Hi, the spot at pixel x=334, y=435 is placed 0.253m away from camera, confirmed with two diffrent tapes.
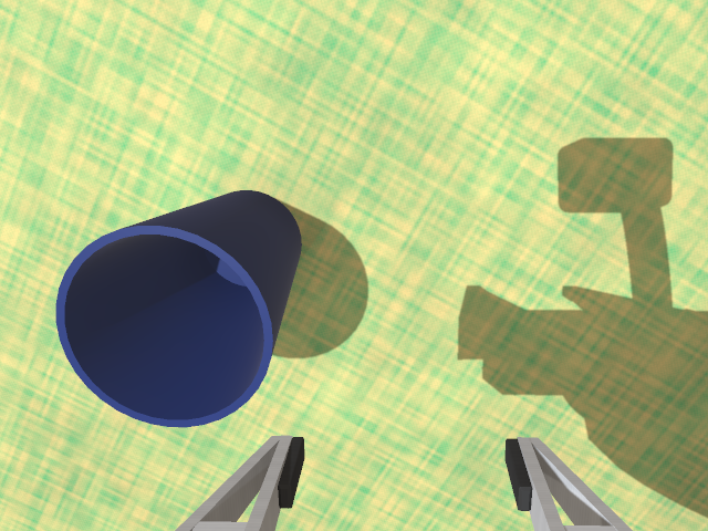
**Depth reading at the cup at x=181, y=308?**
0.206m

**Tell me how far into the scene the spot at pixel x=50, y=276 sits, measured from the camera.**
0.244m

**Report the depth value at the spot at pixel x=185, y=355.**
0.19m

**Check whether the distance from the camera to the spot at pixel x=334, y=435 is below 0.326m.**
yes

